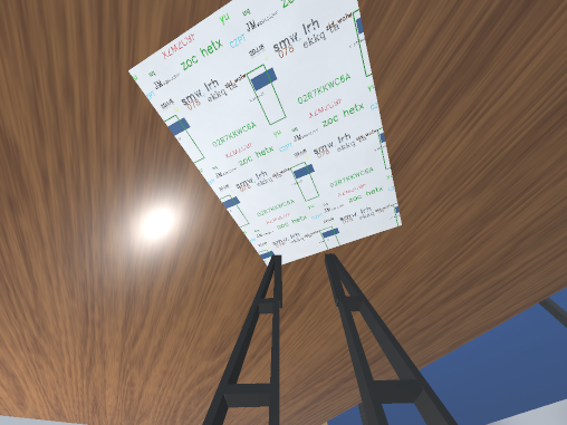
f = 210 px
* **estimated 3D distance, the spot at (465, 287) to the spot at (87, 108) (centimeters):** 59.7
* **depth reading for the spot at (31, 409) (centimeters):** 70.3
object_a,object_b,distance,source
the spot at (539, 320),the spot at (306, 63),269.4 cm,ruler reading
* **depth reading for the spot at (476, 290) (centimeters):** 38.1
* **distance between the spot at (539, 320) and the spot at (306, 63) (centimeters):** 269.4
